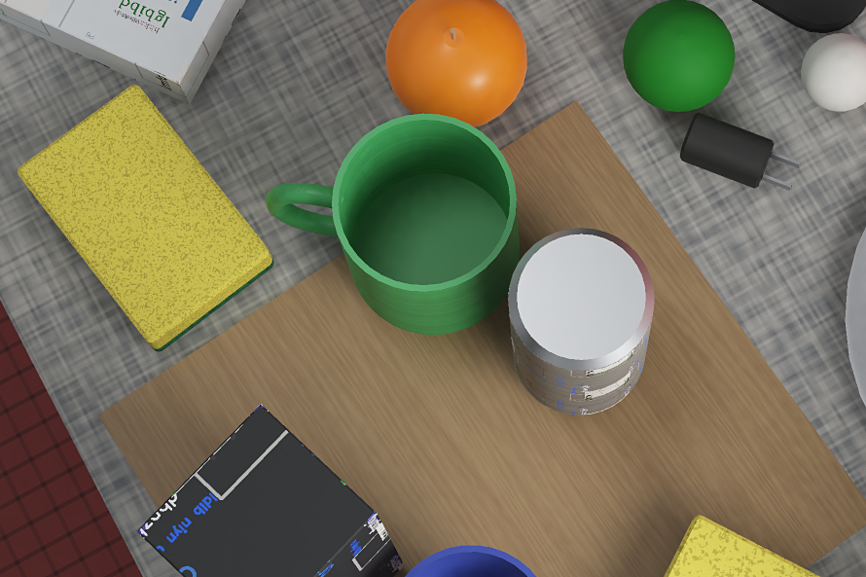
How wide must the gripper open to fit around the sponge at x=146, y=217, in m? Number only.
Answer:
0.073
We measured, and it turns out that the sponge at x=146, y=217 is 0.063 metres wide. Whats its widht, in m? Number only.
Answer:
0.063
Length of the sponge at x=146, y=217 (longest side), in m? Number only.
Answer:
0.1
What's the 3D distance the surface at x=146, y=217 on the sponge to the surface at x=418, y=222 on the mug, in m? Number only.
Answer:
0.116
